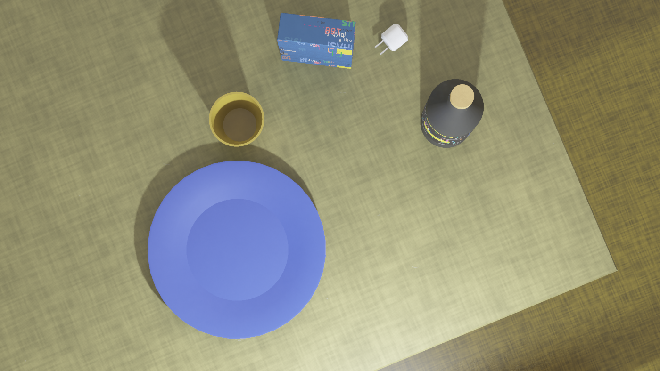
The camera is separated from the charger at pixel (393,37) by 2.3 m.
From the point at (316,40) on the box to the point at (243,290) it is 0.4 m.
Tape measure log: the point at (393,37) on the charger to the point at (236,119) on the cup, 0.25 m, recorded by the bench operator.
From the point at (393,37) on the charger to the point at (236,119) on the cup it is 0.25 m.
